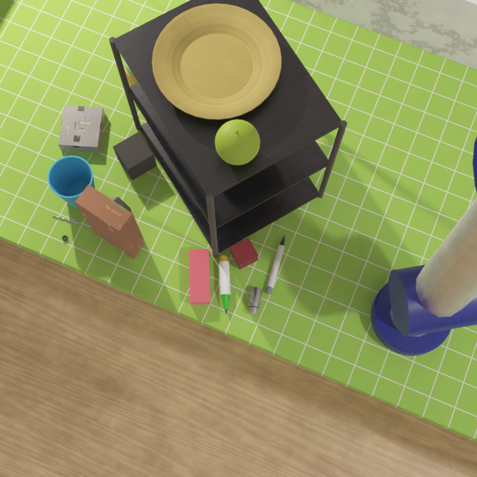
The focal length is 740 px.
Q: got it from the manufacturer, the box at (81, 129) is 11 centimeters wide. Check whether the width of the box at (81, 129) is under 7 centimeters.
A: no
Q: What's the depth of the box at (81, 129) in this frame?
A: 194 centimeters
